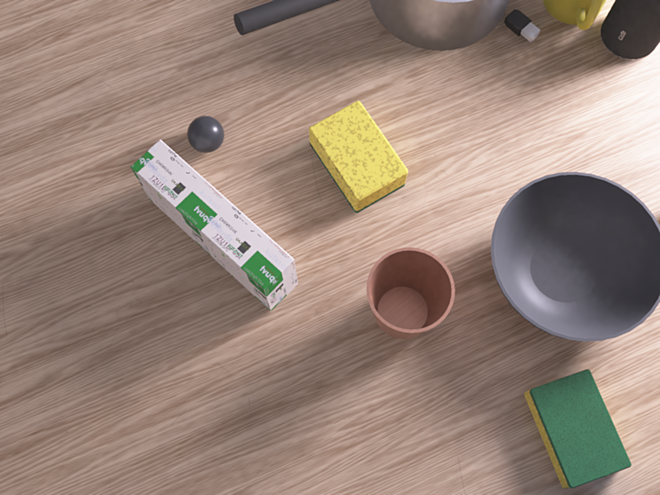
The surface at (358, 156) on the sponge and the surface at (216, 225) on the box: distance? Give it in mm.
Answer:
171 millimetres.
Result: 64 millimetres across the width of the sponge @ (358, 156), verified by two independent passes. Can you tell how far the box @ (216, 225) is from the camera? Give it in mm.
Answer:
685 millimetres.
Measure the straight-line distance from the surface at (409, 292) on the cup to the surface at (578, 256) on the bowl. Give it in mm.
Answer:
167 millimetres.
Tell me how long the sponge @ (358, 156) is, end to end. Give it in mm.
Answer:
95 millimetres.
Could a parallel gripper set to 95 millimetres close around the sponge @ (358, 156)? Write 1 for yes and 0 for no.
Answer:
1
